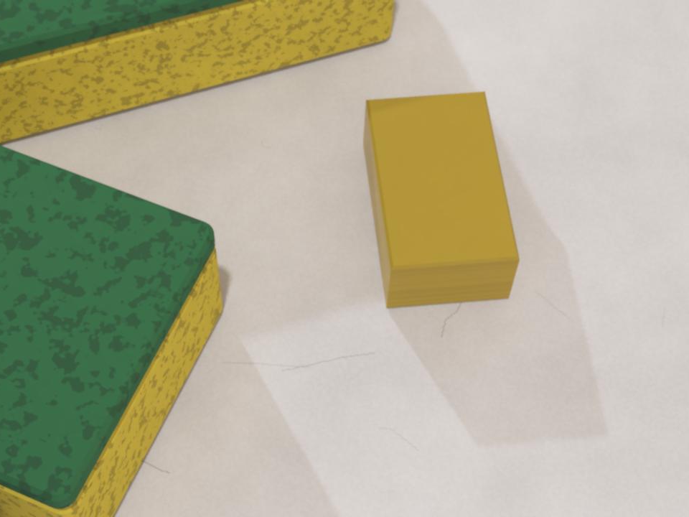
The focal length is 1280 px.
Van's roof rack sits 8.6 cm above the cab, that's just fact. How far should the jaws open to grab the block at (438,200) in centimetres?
3.1 cm

